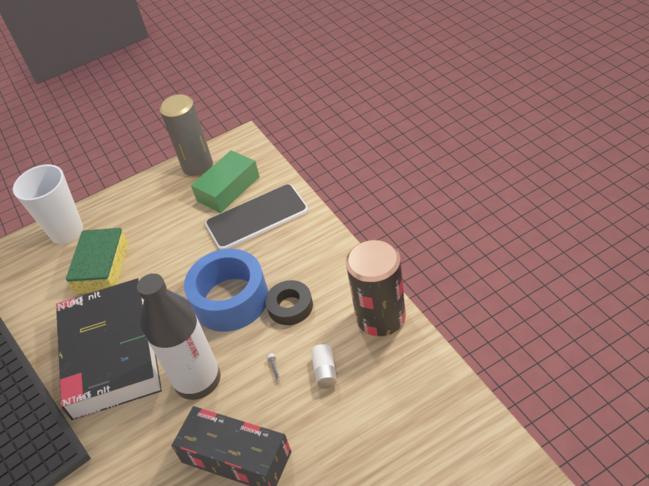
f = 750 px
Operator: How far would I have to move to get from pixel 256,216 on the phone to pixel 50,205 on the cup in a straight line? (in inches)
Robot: 12 in or so.
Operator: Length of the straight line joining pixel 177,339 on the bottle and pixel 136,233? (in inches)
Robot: 14.1 in
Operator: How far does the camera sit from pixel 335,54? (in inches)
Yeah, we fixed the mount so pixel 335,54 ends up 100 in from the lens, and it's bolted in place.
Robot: That's 100 in.
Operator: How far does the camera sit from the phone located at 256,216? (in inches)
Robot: 44.5 in from the camera.
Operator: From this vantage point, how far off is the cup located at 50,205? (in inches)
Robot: 43 in.
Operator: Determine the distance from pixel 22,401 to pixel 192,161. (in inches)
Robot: 17.7 in
